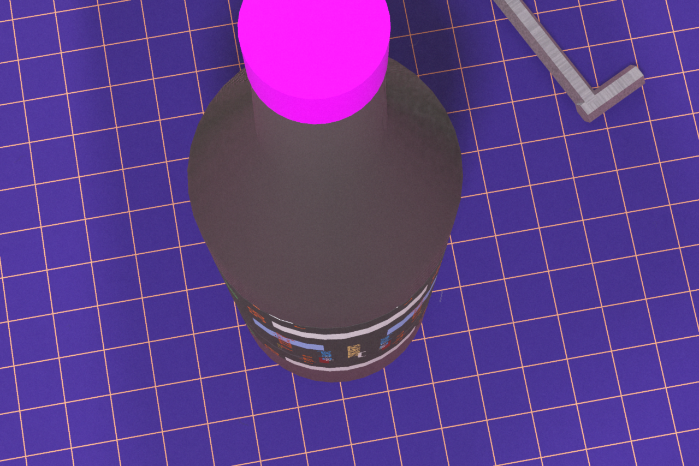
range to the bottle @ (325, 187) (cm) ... 34
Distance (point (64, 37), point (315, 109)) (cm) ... 33.8
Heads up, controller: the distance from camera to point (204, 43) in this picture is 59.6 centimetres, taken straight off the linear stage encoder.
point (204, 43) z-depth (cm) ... 59.6
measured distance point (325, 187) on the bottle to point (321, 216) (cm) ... 1.2
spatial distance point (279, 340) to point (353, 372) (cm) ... 7.1
